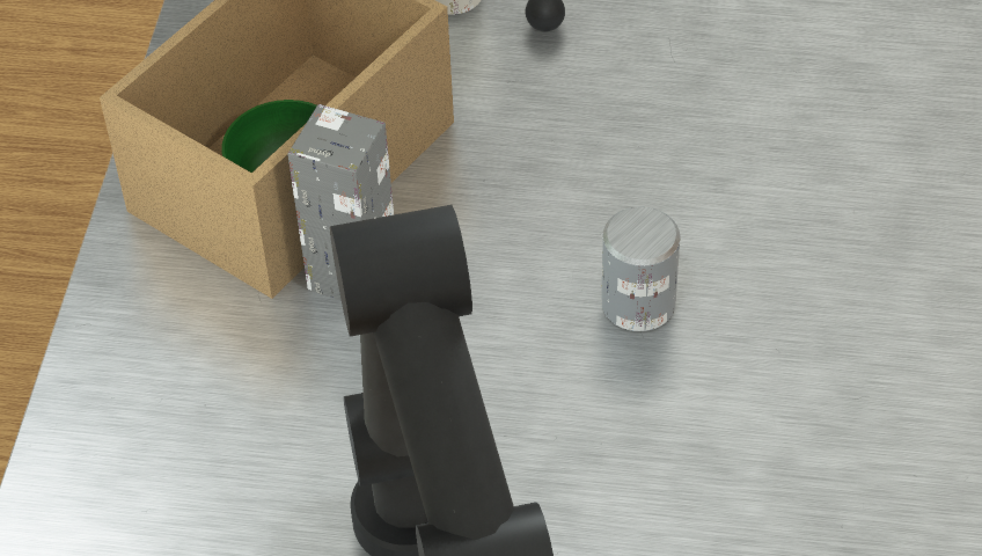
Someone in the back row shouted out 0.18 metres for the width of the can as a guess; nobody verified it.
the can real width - 0.07 metres.
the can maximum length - 0.12 metres.
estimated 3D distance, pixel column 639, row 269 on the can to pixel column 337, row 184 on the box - 0.3 metres.
